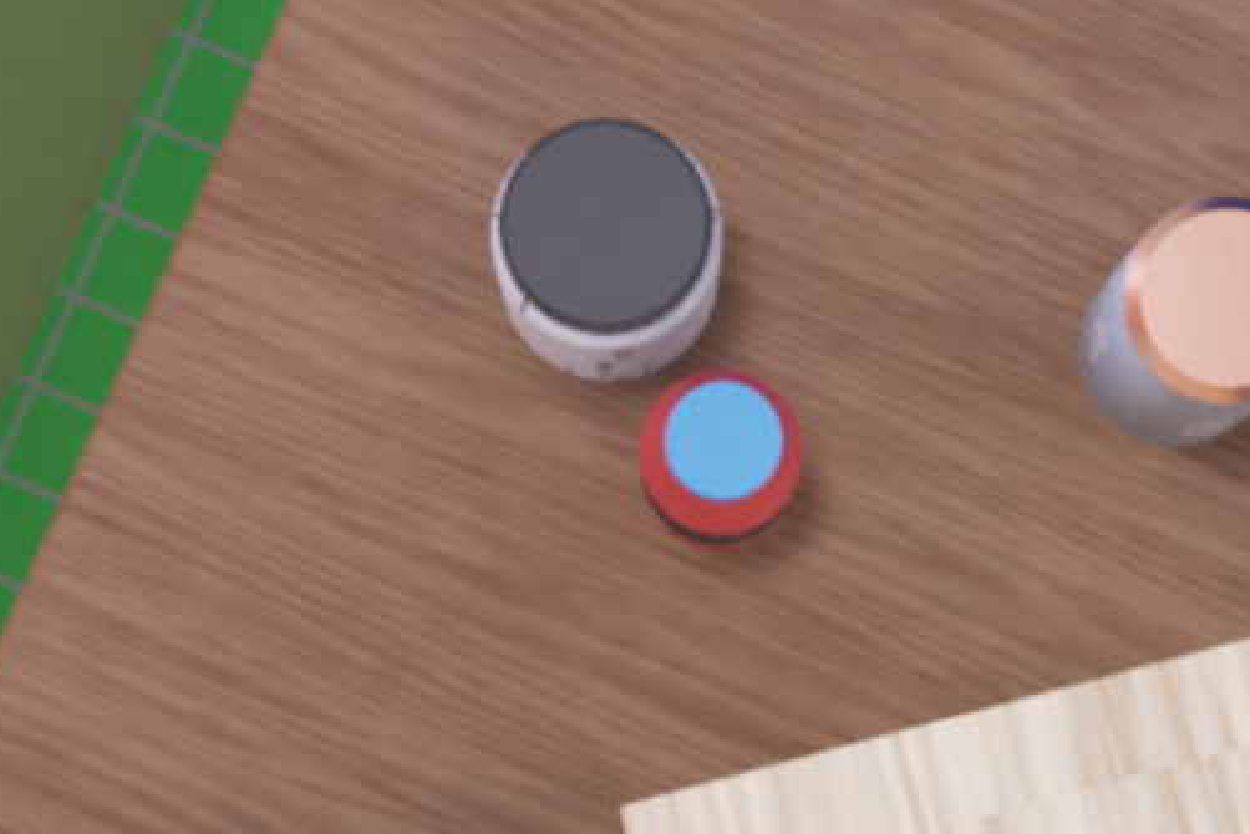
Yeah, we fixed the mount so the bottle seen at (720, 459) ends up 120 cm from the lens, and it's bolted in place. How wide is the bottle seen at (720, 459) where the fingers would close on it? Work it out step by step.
Distance from the camera = 120.0 cm (your figure)
Opposite edges: (644, 434), (795, 484)
Apparent span = √((795 - 644)² + (484 - 434)²) = 159 px
Focal length ≈ 4490 px
Physical span = distance from the camera × apparent span / focal length = 120.0 × 159 / 4490 = 4.2 cm
